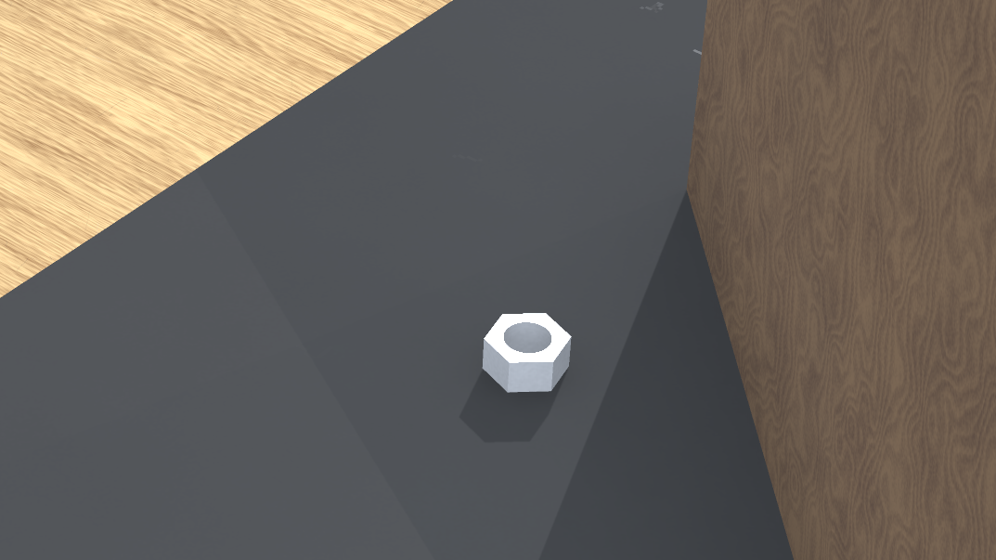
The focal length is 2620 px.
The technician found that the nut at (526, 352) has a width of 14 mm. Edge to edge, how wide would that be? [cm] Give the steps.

Physical span ≈ 1.4 cm (from the question)
Answer: 1.4 cm
